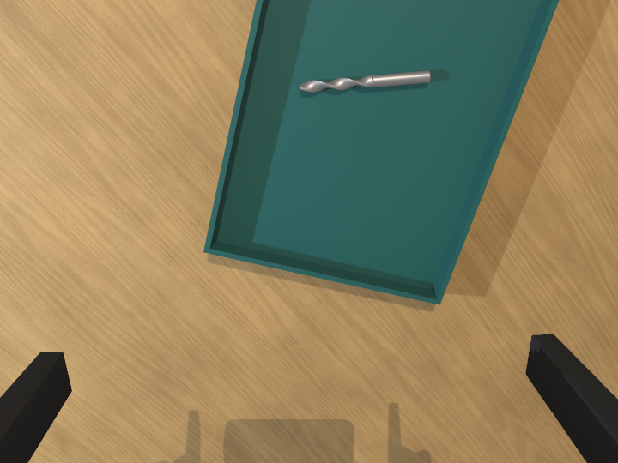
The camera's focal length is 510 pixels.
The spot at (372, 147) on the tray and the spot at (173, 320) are 159 millimeters apart.
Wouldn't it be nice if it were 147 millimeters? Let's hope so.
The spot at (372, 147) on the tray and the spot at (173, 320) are 159 millimeters apart.
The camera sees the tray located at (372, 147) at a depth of 280 millimeters.
